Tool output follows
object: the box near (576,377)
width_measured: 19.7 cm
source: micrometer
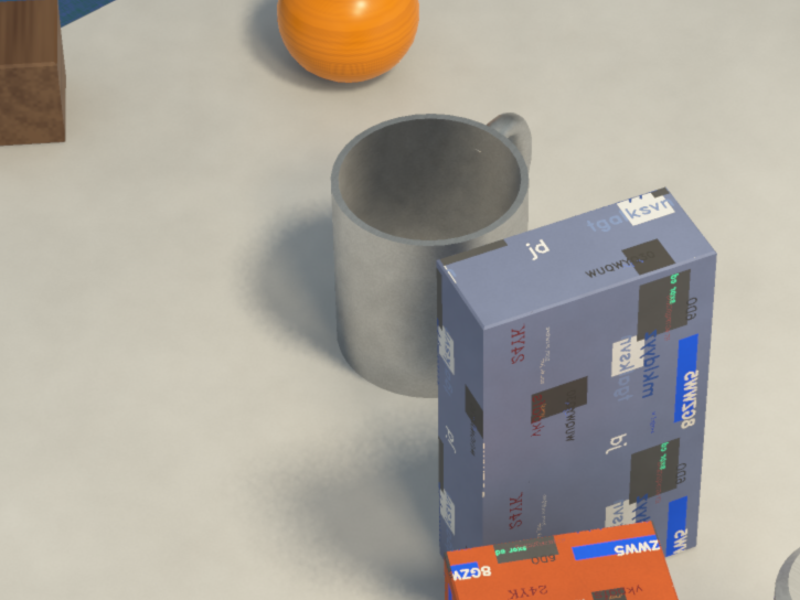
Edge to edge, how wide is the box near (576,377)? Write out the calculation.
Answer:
True size = 19.7 cm (your figure)
Answer: 19.7 cm
